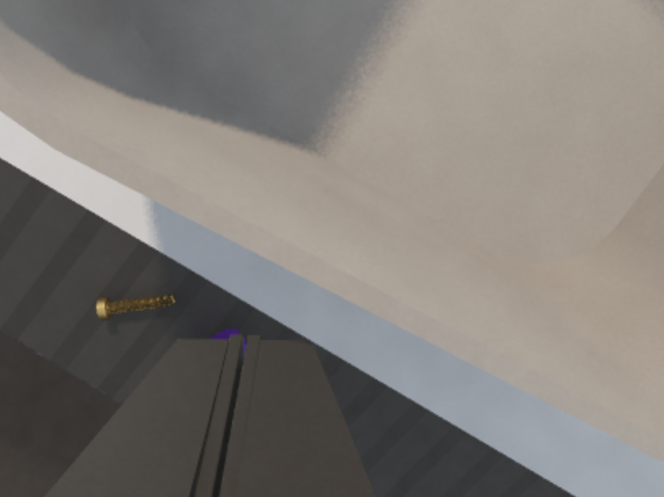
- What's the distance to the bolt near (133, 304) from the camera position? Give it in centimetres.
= 15.1
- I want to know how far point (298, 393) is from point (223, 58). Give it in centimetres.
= 8.4
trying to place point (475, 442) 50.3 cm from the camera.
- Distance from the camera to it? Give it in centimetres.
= 17.7
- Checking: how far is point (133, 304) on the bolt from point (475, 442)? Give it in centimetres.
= 10.2
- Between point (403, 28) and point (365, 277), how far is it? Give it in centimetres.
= 7.8
